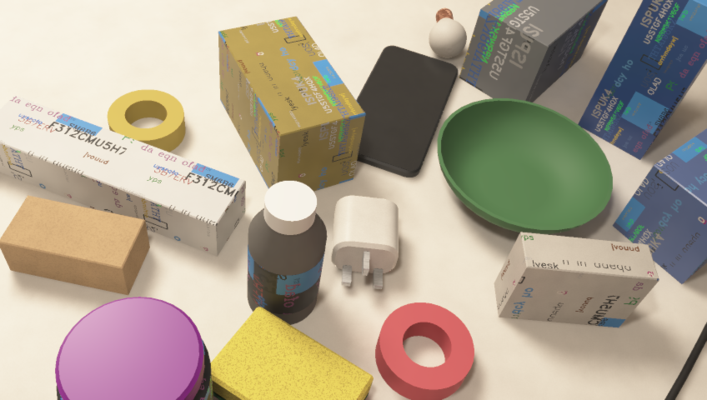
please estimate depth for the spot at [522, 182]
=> I'd say 22 inches.
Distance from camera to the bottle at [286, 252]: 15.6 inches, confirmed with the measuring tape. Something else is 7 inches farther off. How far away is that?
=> It works out to 22.6 inches.
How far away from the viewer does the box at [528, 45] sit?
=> That's 22.6 inches.
